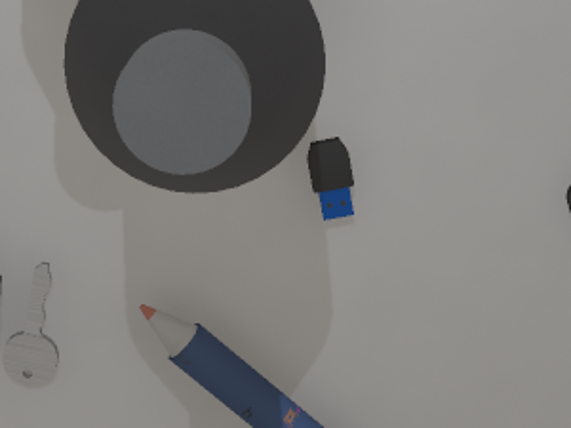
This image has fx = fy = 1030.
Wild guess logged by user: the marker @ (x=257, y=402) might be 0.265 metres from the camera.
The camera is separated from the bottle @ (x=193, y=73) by 0.218 metres.
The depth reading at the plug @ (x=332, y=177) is 0.395 metres.
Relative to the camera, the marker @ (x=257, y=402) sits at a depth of 0.411 metres.
